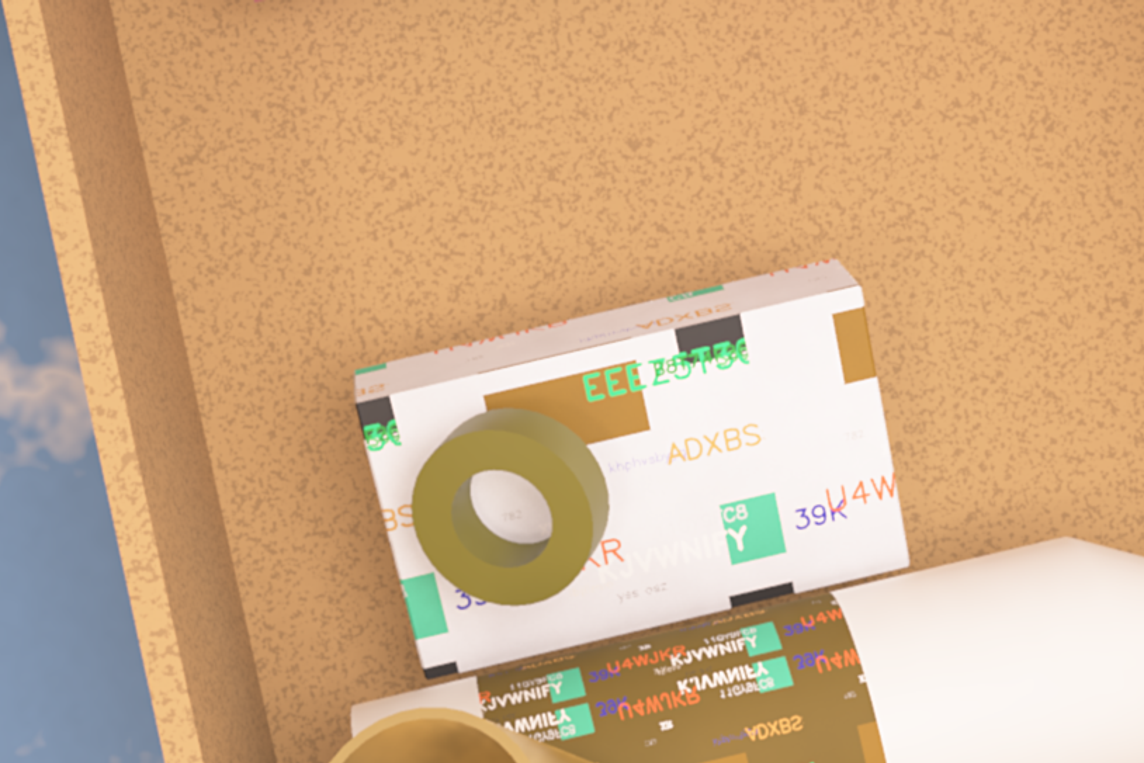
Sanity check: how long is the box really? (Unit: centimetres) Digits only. 16.1
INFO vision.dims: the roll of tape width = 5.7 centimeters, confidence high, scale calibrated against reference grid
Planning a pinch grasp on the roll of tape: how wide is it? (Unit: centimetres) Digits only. 5.7
